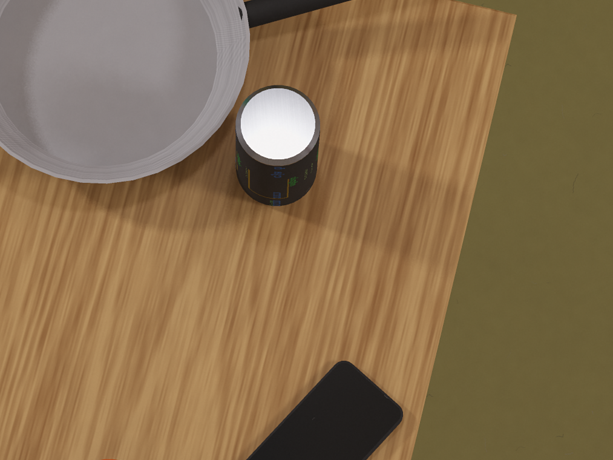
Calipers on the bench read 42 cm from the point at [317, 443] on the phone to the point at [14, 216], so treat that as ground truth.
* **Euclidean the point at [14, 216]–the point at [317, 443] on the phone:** 42 cm.
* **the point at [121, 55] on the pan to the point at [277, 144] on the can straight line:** 28 cm.
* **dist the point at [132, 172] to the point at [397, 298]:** 32 cm.
